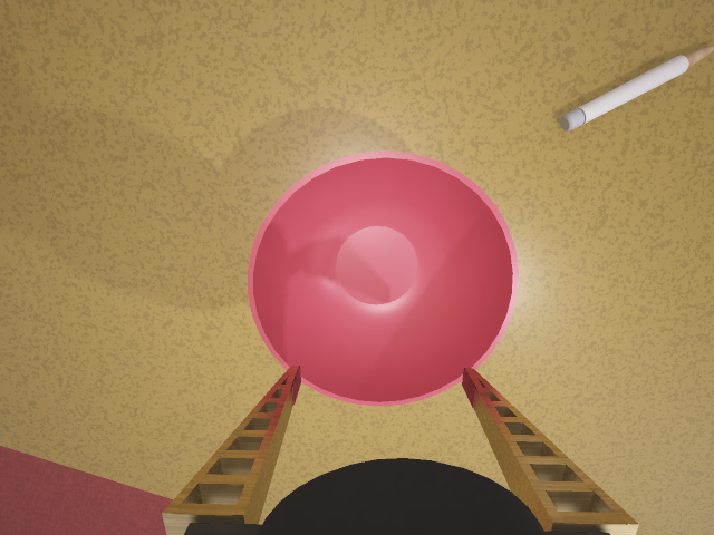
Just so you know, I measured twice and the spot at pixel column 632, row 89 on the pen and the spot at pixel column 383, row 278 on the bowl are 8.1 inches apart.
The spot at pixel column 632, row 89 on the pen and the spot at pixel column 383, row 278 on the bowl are 8.1 inches apart.
